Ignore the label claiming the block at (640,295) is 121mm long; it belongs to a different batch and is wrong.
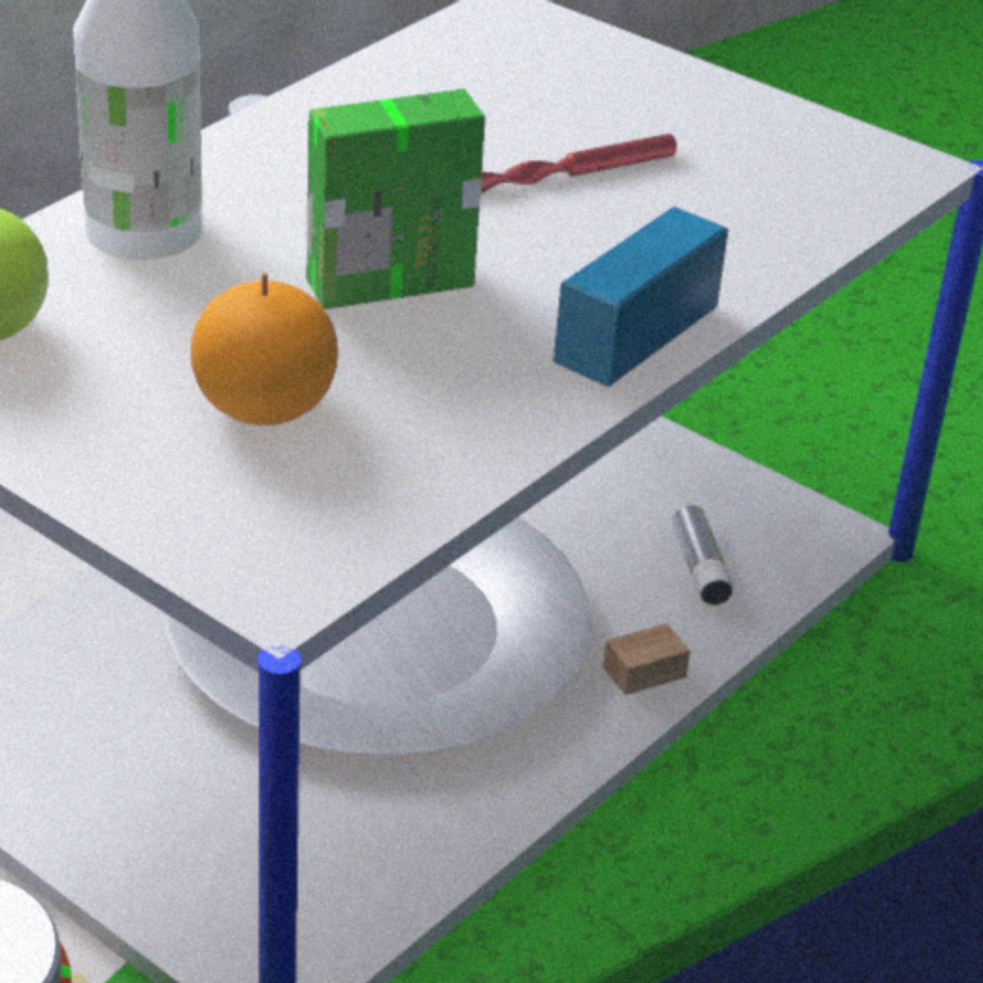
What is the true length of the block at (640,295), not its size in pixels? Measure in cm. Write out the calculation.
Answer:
Depth ≈ 100.5 cm
Endpoints: (553, 357), (727, 230)
Apparent span = sqrt((727 - 553)^2 + (357 - 230)^2) = 215 px
Focal length ≈ 2320 px
True span = depth * apparent span / focal length = 100.5 * 215 / 2320 = 9.3 cm
